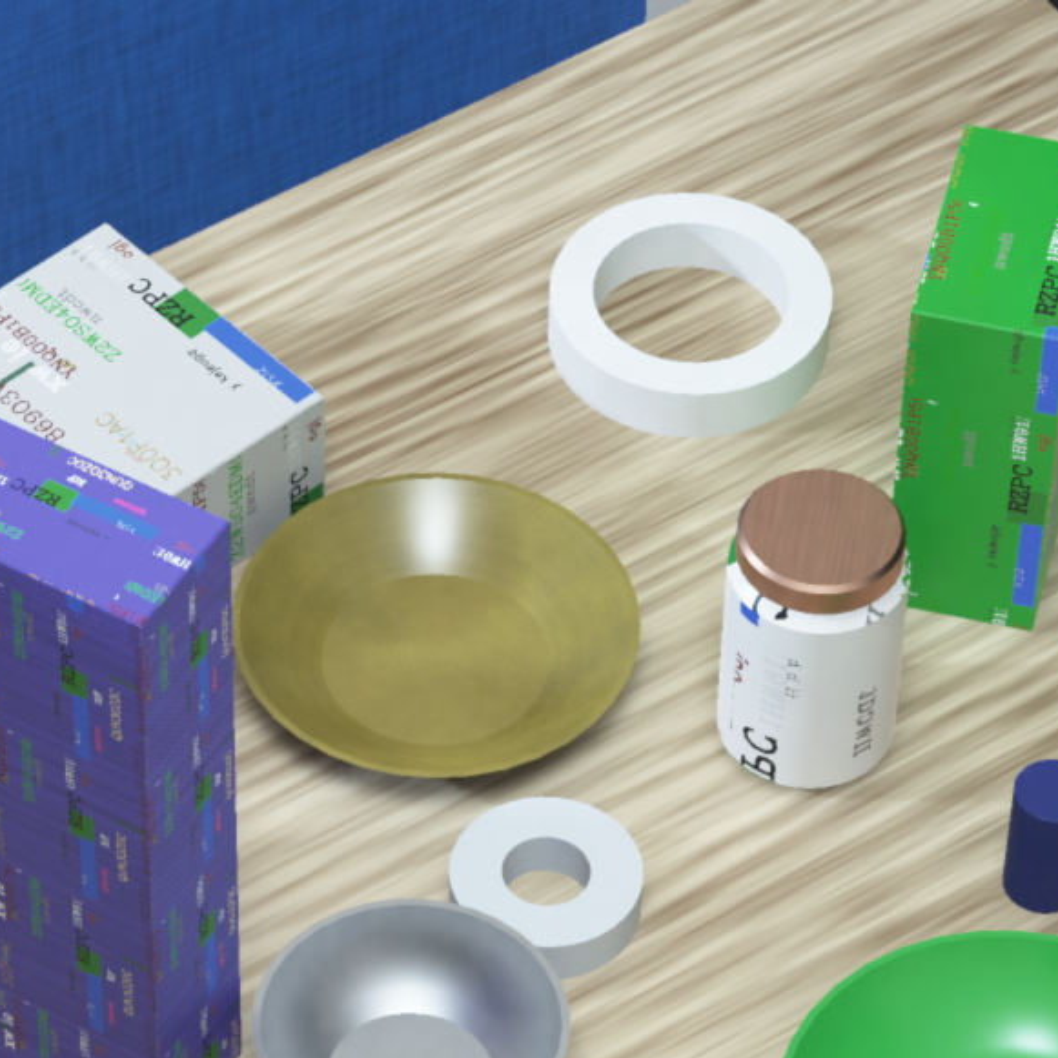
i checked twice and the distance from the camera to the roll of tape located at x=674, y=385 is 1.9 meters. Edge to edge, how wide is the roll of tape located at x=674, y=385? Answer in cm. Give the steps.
Depth ≈ 190.0 cm (your figure)
Endpoints: (550, 315), (829, 315)
Apparent size = 829 - 550 = 279 px
Focal length ≈ 6240 px
Real size = depth * apparent size / focal length = 190.0 * 279 / 6240 = 8.5 cm
